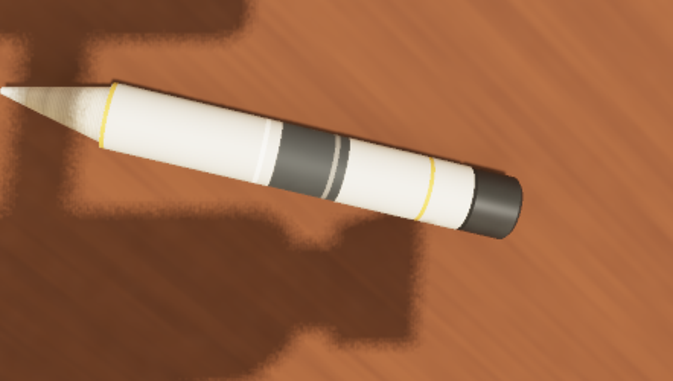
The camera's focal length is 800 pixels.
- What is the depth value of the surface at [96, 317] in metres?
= 0.22
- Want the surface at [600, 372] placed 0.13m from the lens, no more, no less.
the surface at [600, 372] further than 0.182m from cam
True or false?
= True.
